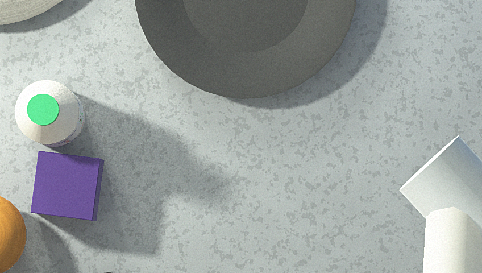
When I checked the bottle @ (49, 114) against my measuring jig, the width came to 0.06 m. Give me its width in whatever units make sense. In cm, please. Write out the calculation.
Real span = 6.0 cm (given)
No estimate is needed, so the answer is 6.0 cm.
